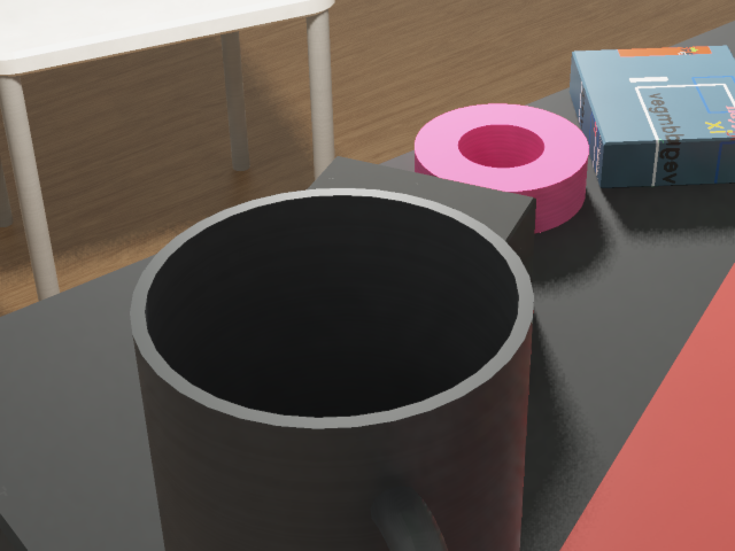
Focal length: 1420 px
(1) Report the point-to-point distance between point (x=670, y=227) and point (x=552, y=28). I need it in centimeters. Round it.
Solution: Approximately 220 cm
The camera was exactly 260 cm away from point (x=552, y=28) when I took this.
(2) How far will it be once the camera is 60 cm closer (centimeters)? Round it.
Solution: 200 cm
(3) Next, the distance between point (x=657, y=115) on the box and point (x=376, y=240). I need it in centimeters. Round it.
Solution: Approximately 24 cm
